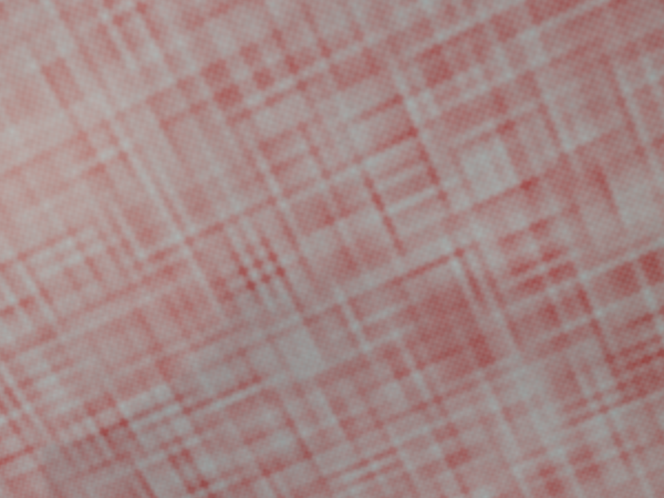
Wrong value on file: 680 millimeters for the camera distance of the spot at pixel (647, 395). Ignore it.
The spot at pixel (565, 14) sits 99 millimeters from the camera.
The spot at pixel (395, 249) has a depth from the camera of 106 millimeters.
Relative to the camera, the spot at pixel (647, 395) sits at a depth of 109 millimeters.
